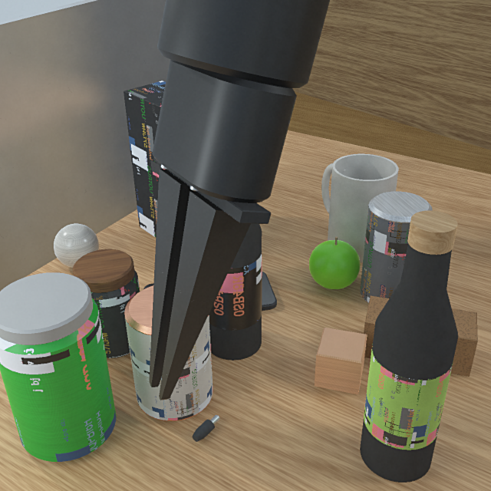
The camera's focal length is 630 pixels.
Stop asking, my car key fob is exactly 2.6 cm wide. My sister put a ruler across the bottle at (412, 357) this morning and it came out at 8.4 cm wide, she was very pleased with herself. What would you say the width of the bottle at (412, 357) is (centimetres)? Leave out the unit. 8.4
